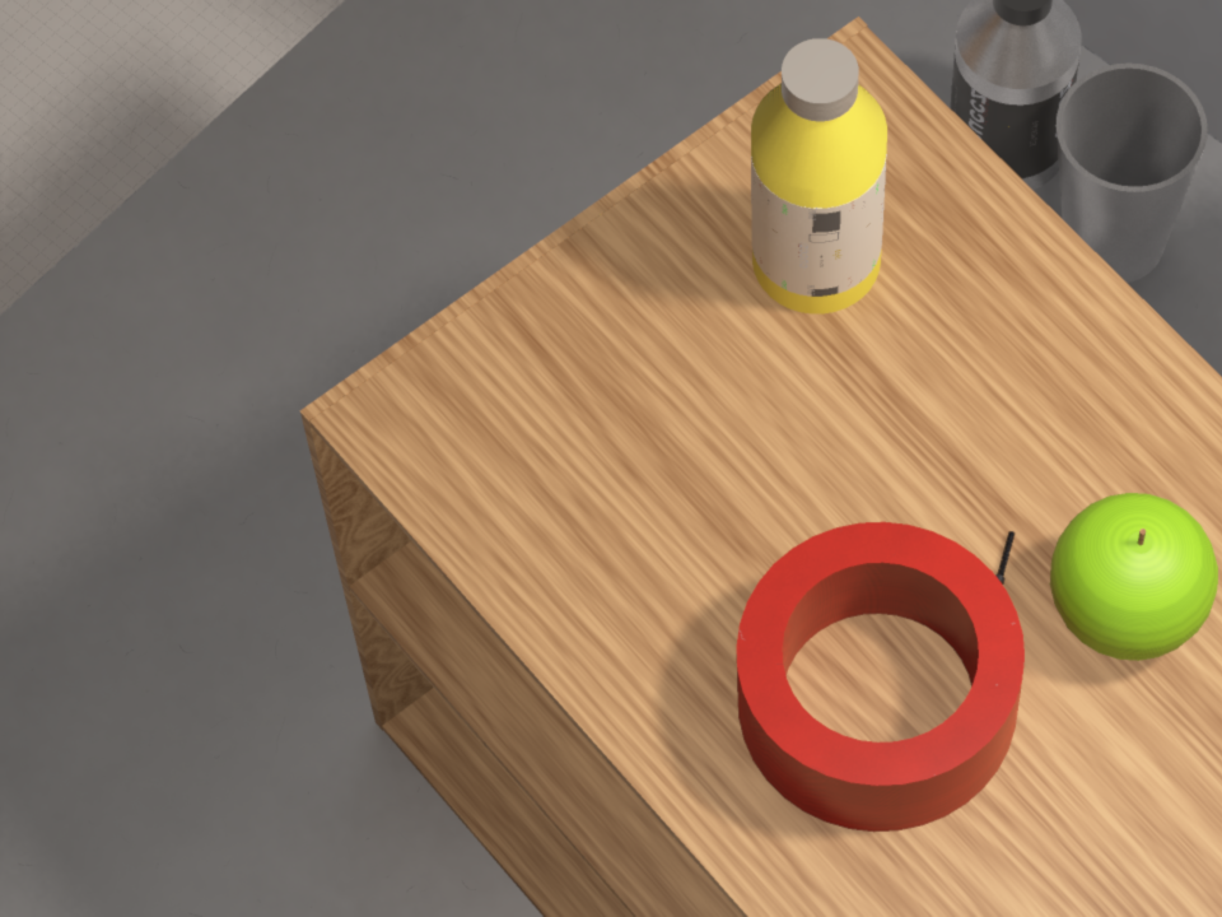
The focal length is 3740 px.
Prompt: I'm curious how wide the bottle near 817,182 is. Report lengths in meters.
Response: ~0.05 meters

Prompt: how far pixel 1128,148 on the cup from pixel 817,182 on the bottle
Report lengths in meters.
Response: ~0.49 meters

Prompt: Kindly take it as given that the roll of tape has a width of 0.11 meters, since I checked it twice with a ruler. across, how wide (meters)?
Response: 0.11 meters

